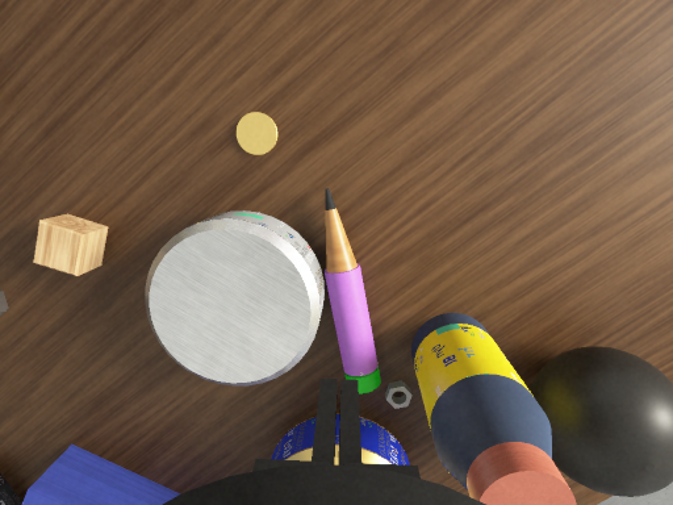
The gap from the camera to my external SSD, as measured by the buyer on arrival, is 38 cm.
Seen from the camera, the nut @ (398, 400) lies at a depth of 24 cm.
